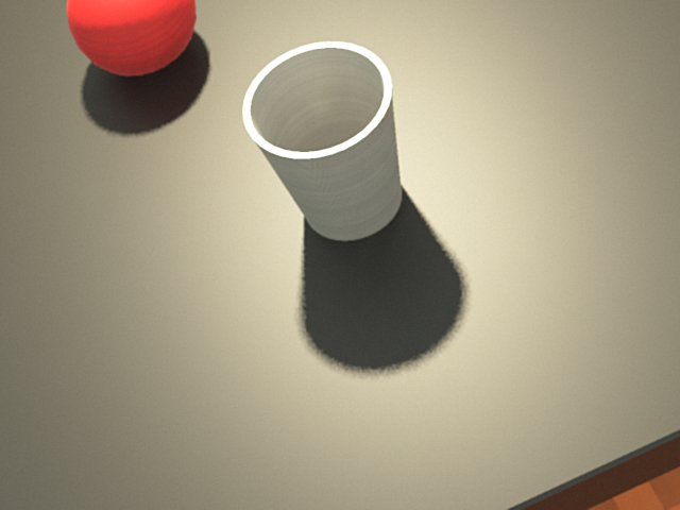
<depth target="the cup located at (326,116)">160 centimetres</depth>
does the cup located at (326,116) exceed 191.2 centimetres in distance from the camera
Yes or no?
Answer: No.
